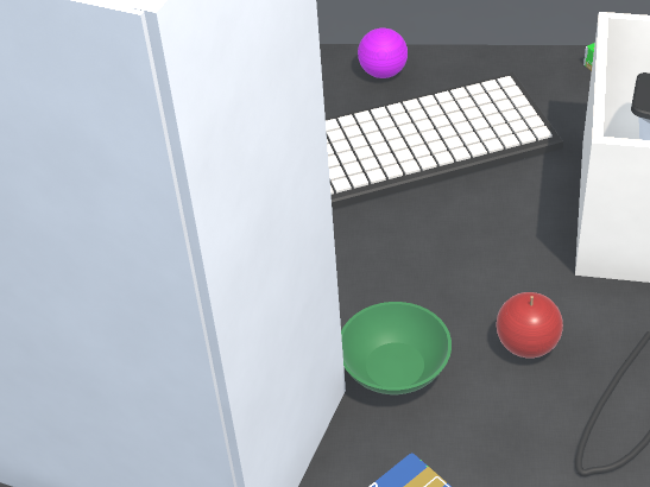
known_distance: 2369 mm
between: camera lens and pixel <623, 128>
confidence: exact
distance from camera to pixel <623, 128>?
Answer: 2369 mm
